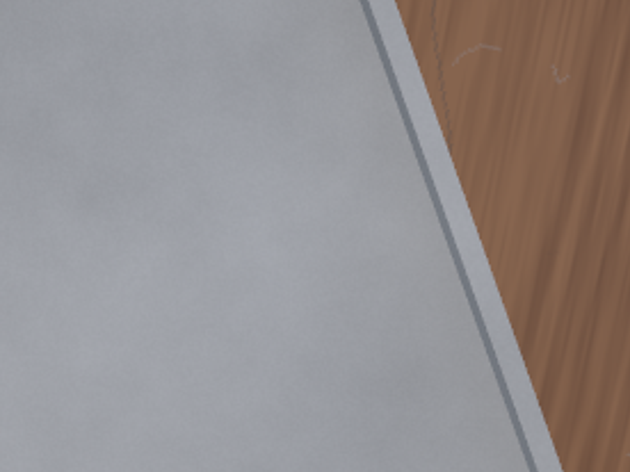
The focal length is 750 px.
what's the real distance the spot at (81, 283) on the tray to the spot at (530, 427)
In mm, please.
105 mm.

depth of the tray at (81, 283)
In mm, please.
176 mm.

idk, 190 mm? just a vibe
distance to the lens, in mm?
176 mm.

